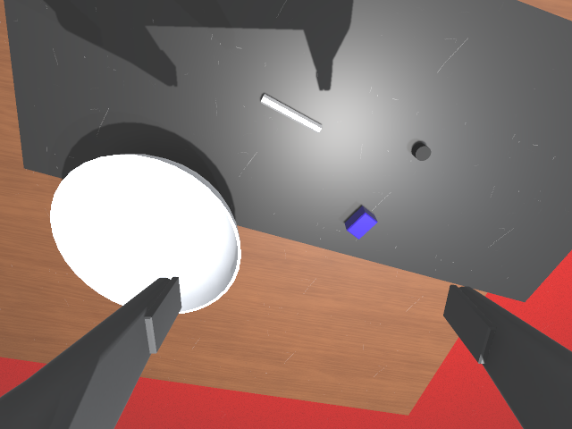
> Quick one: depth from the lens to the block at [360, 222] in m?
0.35 m
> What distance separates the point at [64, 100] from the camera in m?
0.316 m
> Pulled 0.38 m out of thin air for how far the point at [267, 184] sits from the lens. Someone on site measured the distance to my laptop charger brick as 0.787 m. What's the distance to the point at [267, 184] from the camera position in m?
0.352 m
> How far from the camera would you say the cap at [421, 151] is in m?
0.315 m
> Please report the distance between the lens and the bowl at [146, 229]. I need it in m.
0.381 m
